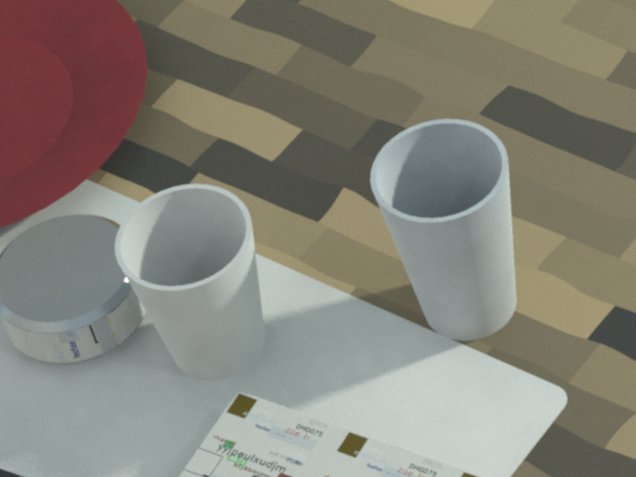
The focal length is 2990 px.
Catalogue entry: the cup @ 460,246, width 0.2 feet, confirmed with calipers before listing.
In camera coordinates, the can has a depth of 5.2 feet.
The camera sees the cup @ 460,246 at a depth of 4.8 feet.
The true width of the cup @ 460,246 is 0.2 feet.
